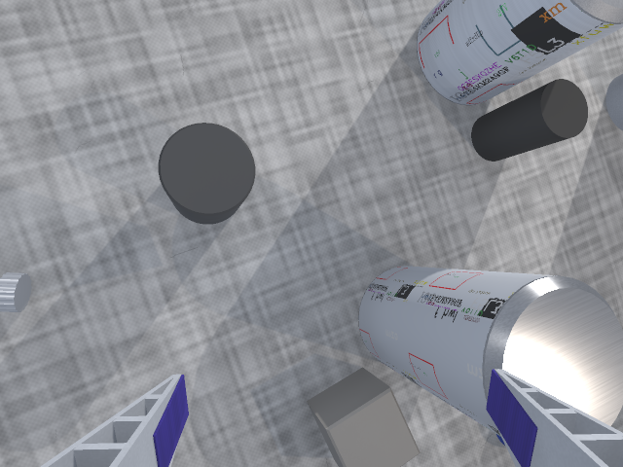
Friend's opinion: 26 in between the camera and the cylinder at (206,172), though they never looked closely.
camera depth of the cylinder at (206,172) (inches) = 6.8
